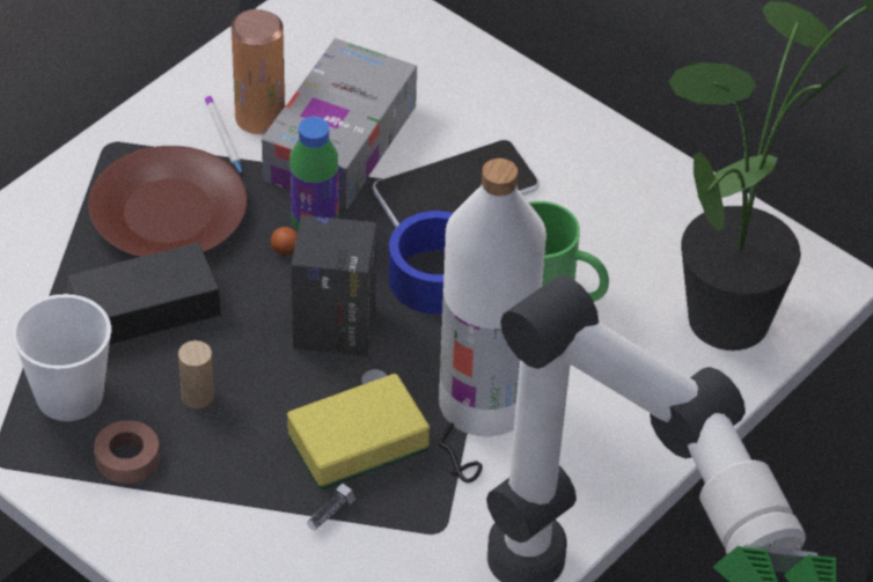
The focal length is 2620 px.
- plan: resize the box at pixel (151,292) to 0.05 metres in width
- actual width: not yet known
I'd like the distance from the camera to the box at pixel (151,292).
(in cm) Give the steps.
Physical span ≈ 7.5 cm
Opposite edges: (135, 258), (154, 332)
Span in the image = √((154 − 135)² + (332 − 258)²) = 76 px
Depth = focal length × physical span / span in the image = 2620 × 7.5 / 76 = 258.6 cm
